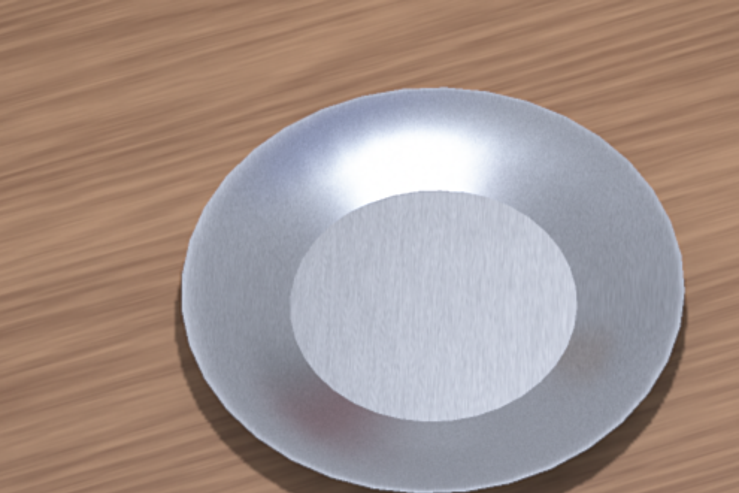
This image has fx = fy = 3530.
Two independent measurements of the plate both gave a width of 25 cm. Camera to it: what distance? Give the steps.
Actual size ≈ 25.0 cm (given)
Opposite edges: (182, 290), (683, 290)
Size in pixels = 683 - 182 = 501 px
Distance from the camera = focal length × actual size / size in pixels = 3530 × 25.0 / 501 = 176.1 cm
